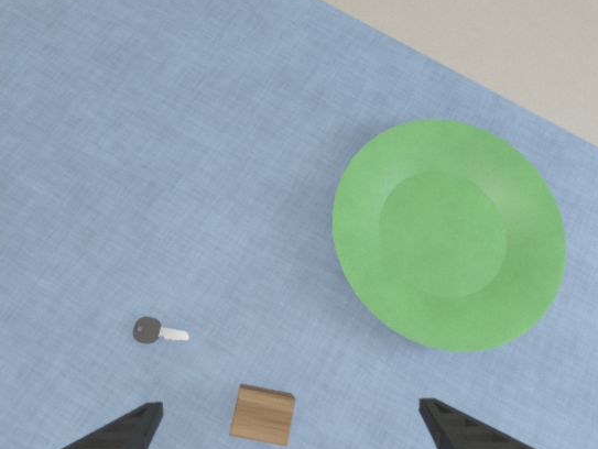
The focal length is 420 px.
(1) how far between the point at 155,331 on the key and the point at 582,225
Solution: About 35.6 cm
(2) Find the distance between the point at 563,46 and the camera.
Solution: About 124.8 cm
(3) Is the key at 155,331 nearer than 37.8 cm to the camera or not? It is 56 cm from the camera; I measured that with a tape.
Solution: No
